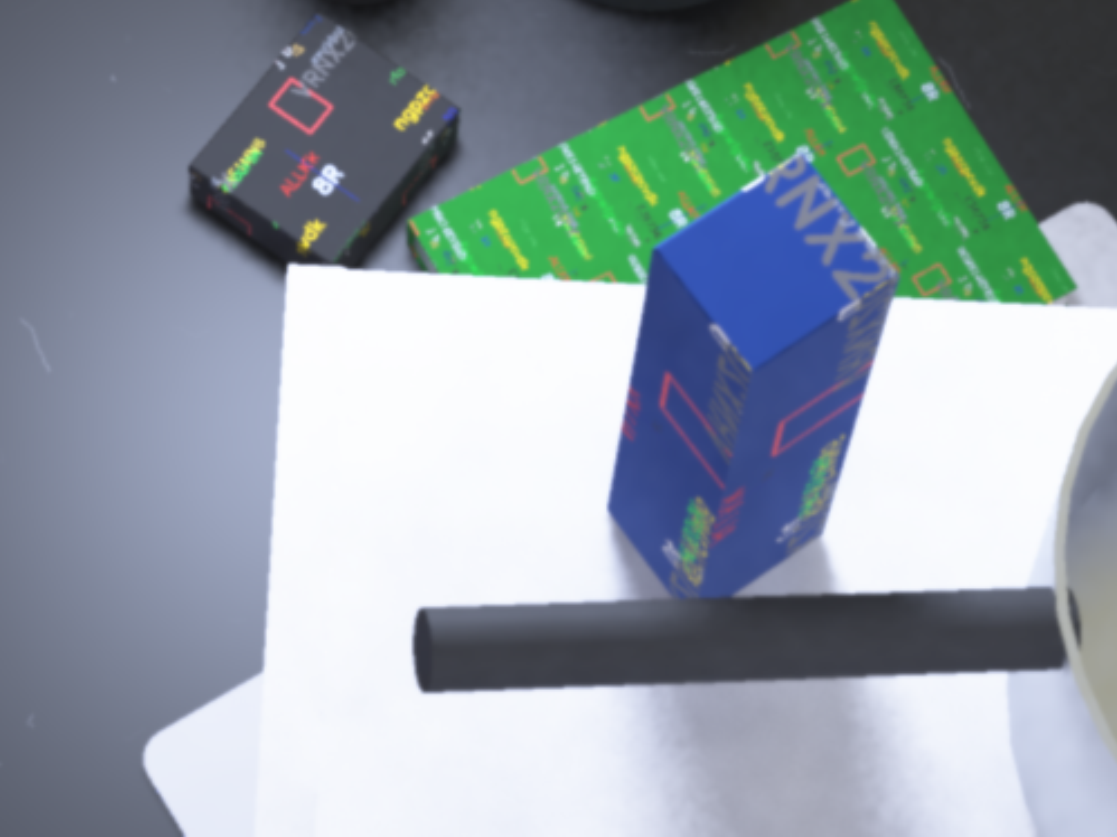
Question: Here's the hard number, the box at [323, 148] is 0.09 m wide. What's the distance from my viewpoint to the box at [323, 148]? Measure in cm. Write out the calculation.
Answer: True size ≈ 9.0 cm (your figure)
Endpoints: (251, 91), (397, 209)
Size in pixels = √((397 - 251)² + (209 - 91)²) = 188 px
Focal length ≈ 5070 px
Depth = focal length · true size / size in pixels = 5070 · 9.0 / 188 = 242.7 cm
